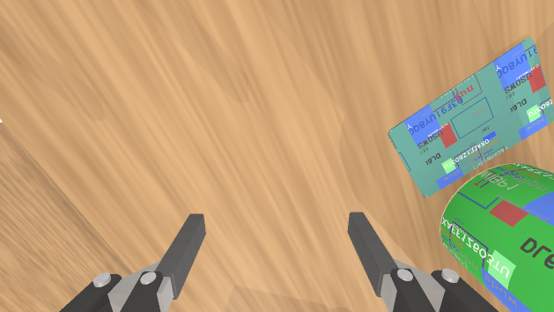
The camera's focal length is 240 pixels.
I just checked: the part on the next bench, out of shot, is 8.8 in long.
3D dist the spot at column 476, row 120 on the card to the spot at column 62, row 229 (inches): 19.9
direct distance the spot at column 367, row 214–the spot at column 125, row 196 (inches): 5.9
